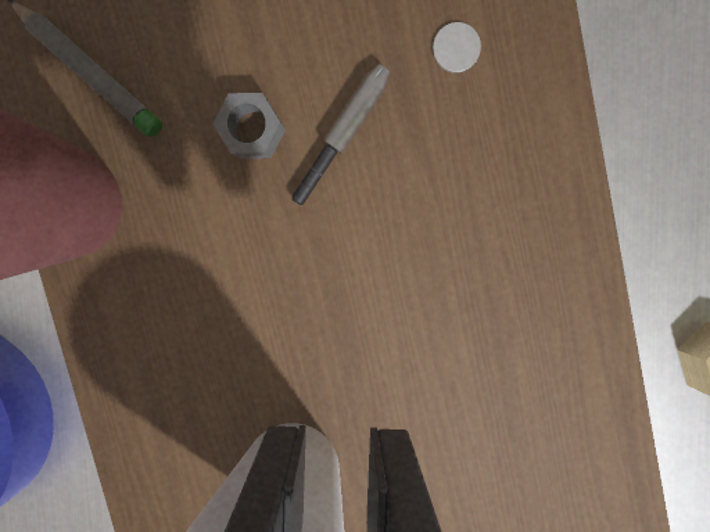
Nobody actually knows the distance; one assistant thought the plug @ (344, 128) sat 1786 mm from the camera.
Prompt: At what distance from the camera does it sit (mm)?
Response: 183 mm.

